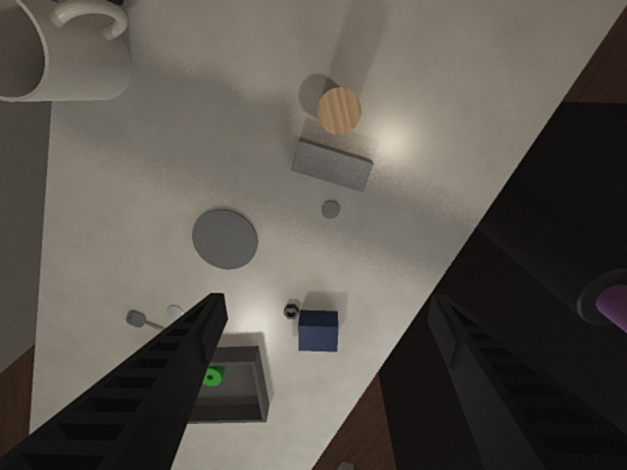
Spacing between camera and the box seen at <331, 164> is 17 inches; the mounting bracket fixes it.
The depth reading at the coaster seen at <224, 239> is 19.9 inches.
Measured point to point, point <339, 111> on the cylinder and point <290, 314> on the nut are 14 inches apart.
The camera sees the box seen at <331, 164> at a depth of 17 inches.
